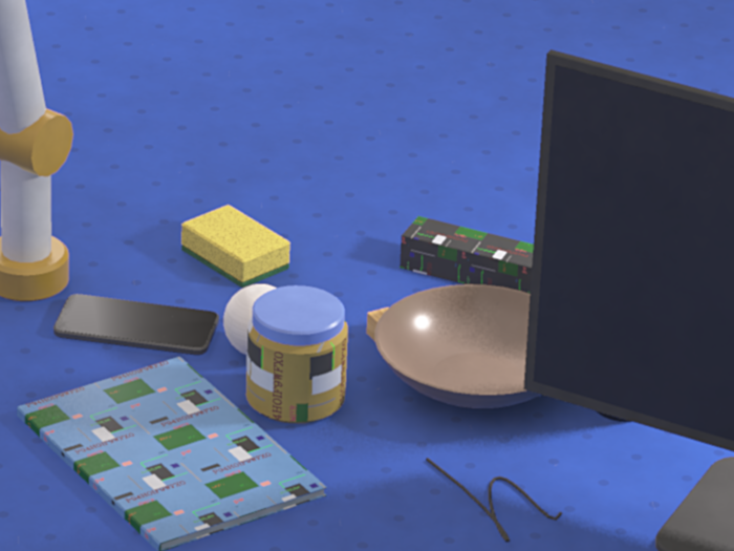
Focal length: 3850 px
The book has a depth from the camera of 3.4m.
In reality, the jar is 0.1m wide.
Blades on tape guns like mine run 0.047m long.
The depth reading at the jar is 3.4m.
